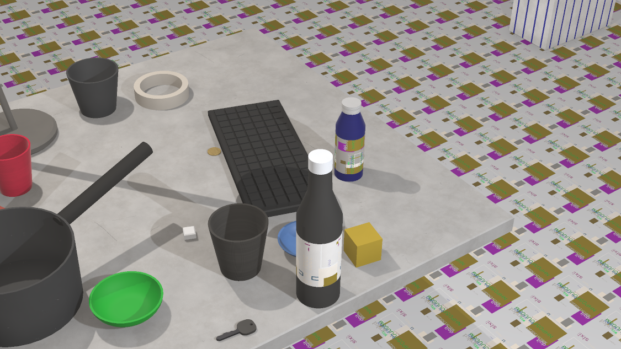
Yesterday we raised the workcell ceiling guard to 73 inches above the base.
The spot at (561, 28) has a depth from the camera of 137 inches.
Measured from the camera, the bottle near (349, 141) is 54 inches away.
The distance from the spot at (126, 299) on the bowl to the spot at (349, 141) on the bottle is 16 inches.
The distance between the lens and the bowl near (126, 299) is 47 inches.
